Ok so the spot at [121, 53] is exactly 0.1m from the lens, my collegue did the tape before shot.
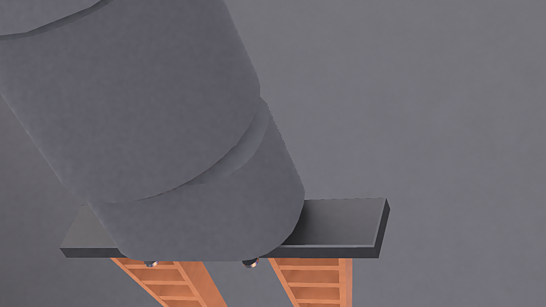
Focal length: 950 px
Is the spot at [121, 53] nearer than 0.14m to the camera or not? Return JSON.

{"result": true}

